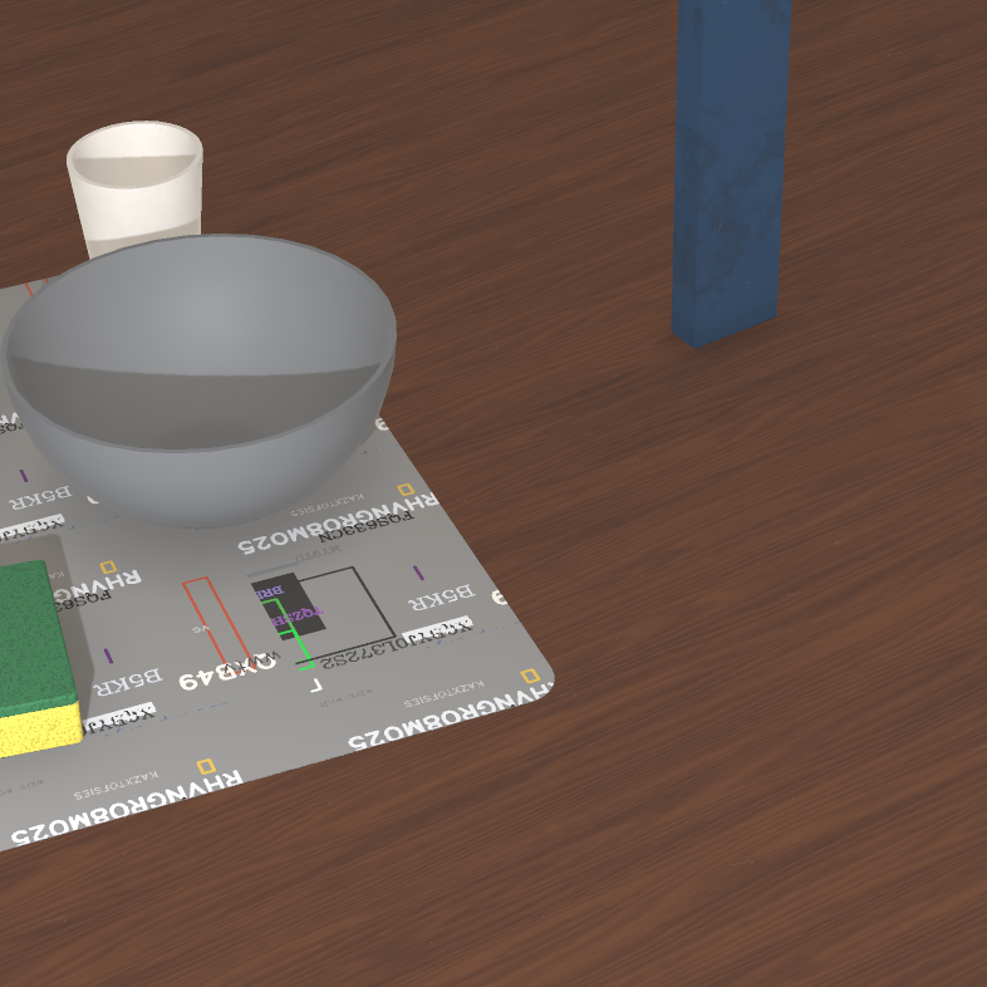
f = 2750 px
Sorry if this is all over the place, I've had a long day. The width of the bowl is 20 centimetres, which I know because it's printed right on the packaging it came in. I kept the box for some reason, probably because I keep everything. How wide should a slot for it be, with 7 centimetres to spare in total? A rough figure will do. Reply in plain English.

That comes to 27 centimetres.

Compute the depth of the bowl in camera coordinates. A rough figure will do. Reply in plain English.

Depth: 150 centimetres.

